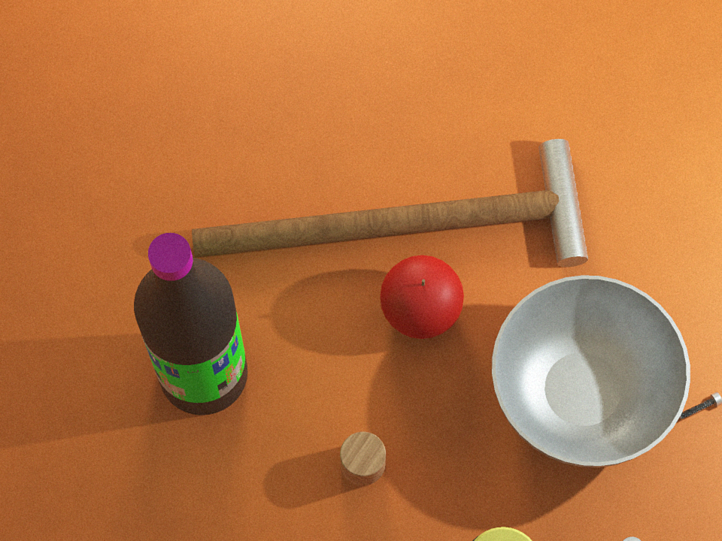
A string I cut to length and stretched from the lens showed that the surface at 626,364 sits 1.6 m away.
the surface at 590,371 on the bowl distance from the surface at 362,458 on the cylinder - 0.21 m.
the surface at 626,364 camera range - 1.6 m.
